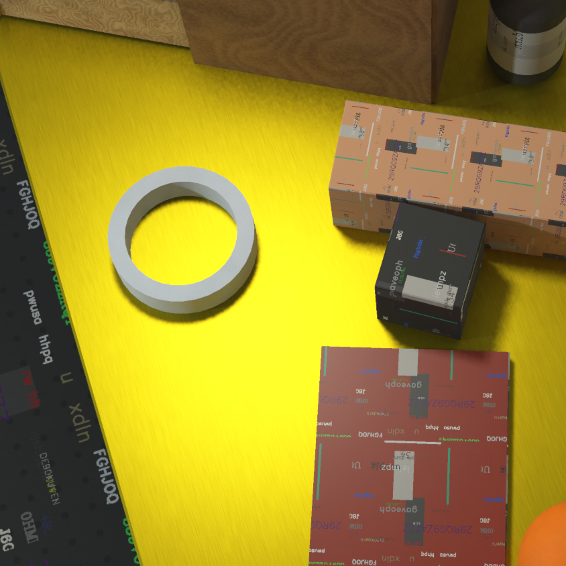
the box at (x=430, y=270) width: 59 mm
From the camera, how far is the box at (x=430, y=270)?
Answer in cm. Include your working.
Actual span = 5.9 cm (given)
Edges: (383, 258), (476, 282)
Apparent span = √((476 - 383)² + (282 - 258)²) = 96 px
Focal length ≈ 1690 px
Distance from the camera = focal length · actual span / apparent span = 1690 · 5.9 / 96 = 103.9 cm
